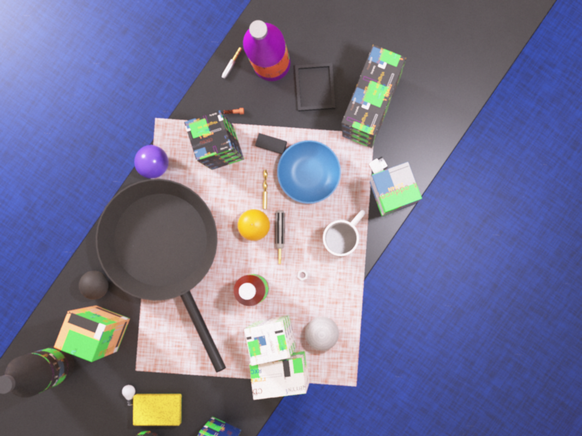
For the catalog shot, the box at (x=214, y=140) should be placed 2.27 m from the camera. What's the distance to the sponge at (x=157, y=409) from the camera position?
Around 1.96 m.
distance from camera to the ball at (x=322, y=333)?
That's 1.93 m.
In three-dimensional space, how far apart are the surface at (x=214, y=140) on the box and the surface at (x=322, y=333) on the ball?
Roughly 0.43 m.
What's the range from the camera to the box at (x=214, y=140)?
About 1.8 m.
